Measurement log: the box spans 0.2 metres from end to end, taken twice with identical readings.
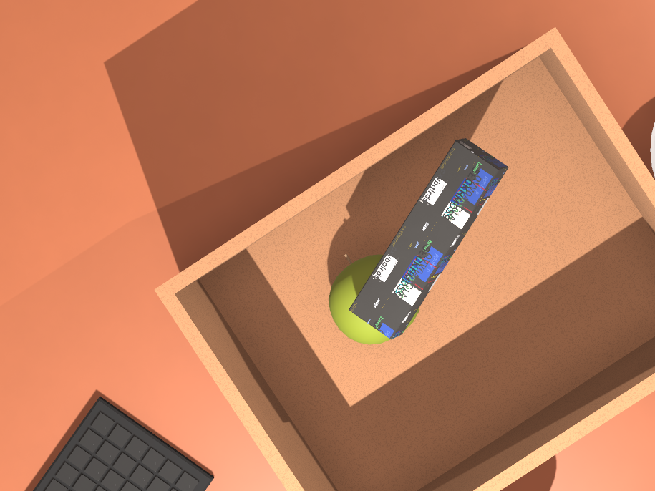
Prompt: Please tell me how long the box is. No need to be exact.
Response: 0.2 metres.

